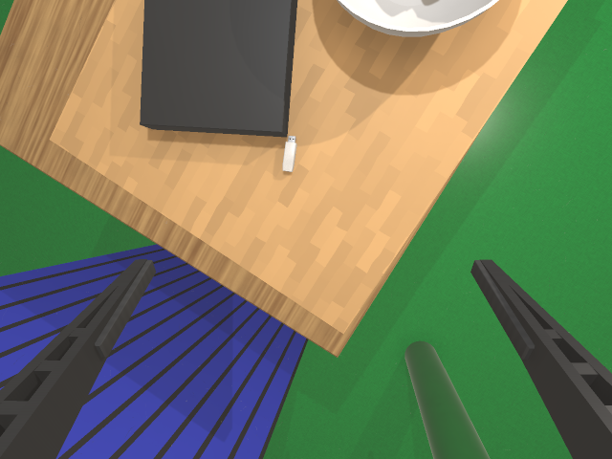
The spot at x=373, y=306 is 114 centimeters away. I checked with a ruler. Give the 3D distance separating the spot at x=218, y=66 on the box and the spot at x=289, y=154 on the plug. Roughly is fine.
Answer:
12 centimeters
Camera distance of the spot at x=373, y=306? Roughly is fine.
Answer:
114 centimeters
